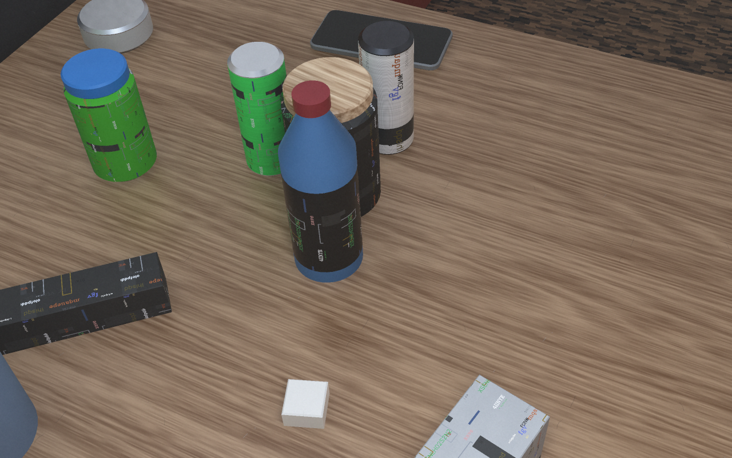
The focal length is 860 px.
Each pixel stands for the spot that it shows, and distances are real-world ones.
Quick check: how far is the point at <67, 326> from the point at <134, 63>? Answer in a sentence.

Measured point to point, the point at <67, 326> and the point at <134, 63> are 0.392m apart.

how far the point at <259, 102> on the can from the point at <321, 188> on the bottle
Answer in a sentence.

Between the point at <259, 102> on the can and the point at <321, 188> on the bottle, the distance is 0.153m.

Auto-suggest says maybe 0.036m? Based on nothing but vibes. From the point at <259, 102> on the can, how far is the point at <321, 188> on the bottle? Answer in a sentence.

Taking depth into account, the point at <259, 102> on the can and the point at <321, 188> on the bottle are 0.153m apart.

